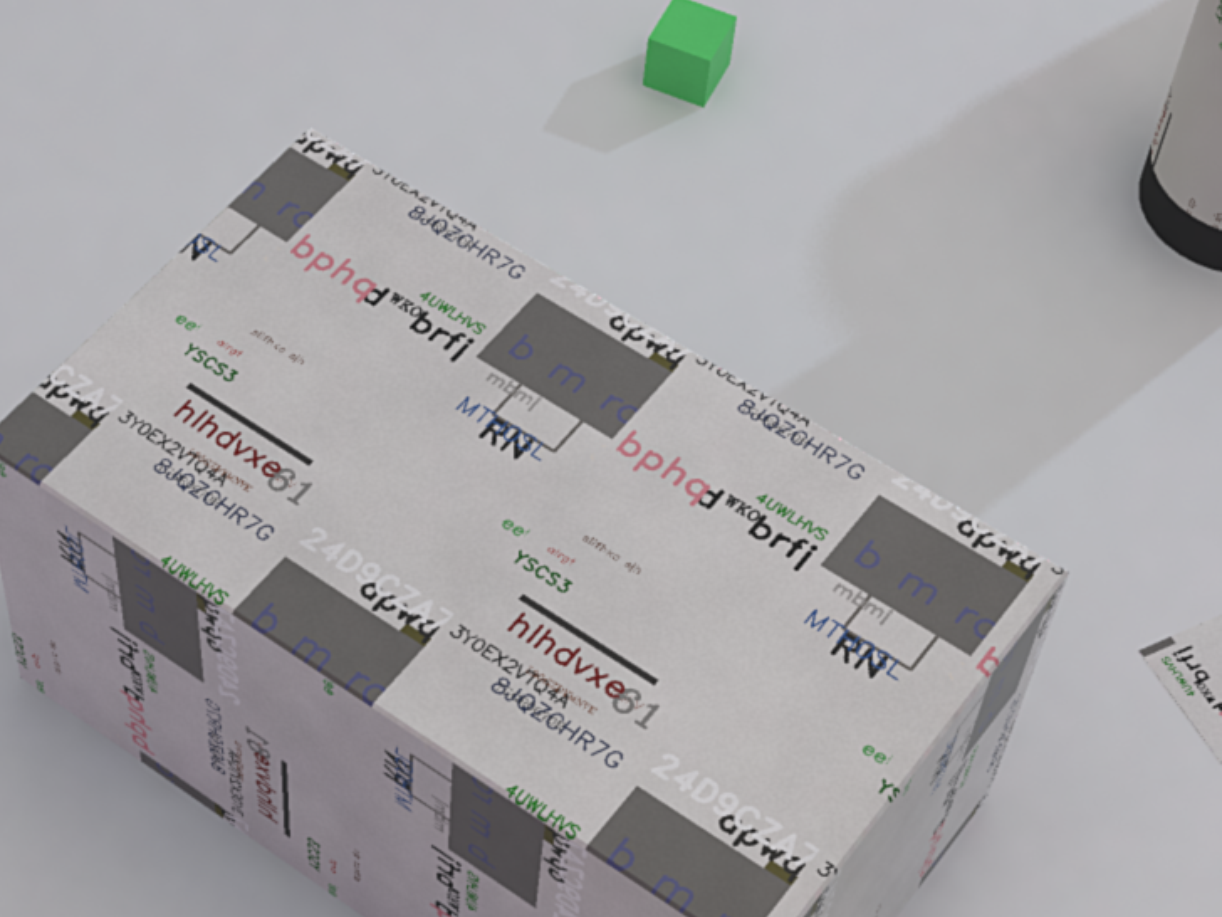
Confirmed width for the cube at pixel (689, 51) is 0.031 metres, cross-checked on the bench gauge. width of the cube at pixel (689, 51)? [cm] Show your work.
True size = 3.1 cm (from the question)
There's nothing to calculate: the width is 3.1 cm.
